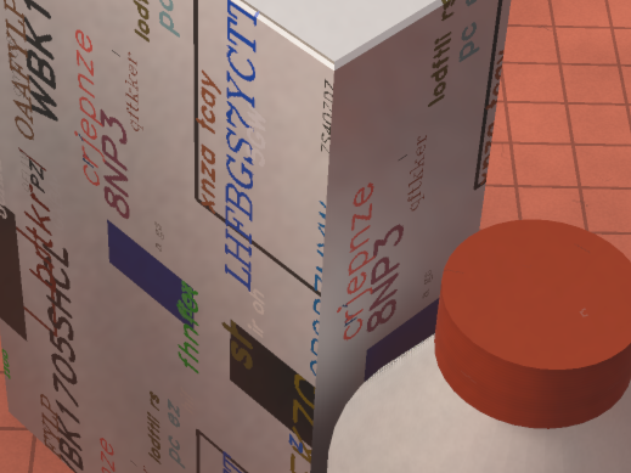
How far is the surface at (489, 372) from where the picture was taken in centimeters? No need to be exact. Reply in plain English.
27 centimeters.

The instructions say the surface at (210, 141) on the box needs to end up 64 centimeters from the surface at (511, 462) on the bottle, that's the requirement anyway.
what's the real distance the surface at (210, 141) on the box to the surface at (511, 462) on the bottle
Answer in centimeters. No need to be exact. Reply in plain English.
Looks like 7 centimeters.

